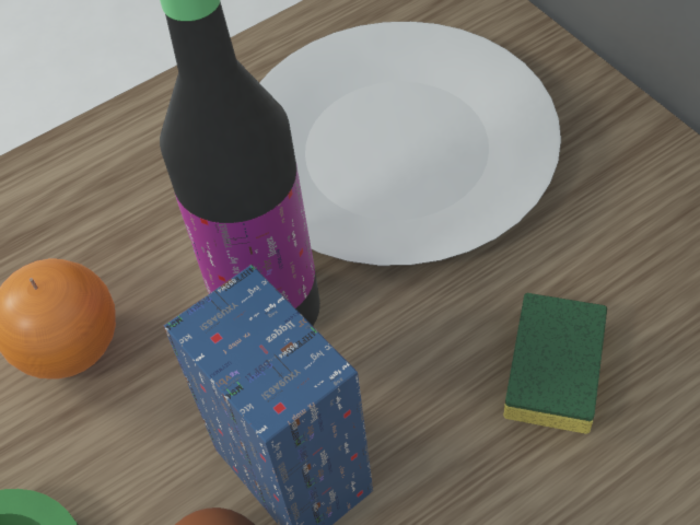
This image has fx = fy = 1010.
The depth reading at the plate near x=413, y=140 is 81 centimetres.
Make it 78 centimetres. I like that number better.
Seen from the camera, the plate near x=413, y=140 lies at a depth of 81 centimetres.
